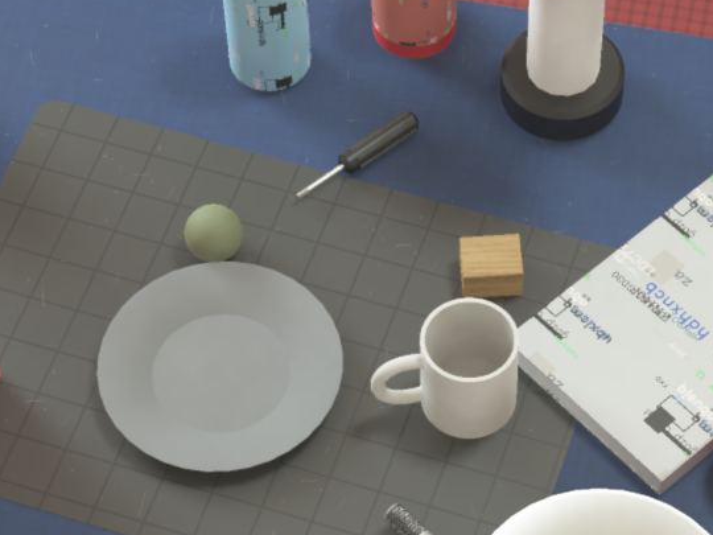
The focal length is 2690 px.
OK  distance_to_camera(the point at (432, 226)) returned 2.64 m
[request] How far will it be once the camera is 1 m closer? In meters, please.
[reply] 1.64
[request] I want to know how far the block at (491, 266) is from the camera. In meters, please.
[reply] 2.57
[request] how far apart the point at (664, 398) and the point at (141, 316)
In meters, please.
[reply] 0.5
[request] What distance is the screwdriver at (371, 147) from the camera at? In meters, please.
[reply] 2.67
